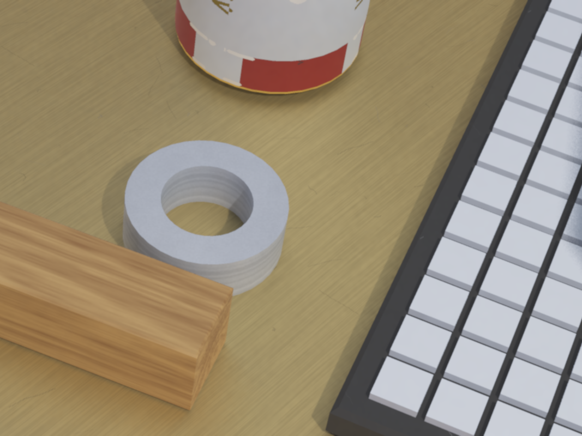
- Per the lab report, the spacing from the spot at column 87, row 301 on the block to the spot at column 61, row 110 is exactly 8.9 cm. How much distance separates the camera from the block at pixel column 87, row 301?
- 37.5 cm
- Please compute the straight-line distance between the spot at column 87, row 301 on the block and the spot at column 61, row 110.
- 8.9 cm
